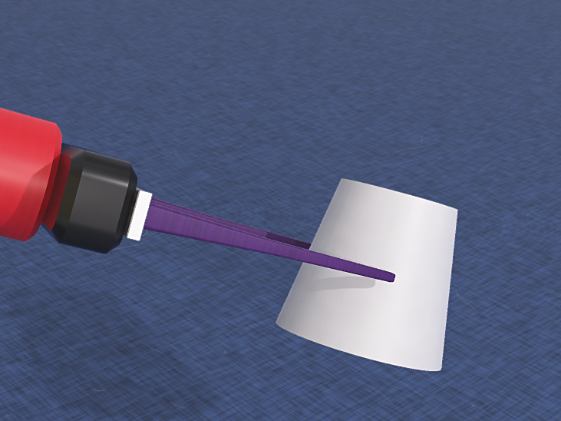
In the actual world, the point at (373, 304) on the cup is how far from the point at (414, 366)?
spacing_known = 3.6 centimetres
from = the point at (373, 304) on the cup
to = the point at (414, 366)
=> 3.6 centimetres.
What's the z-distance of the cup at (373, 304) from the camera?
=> 49.1 centimetres.
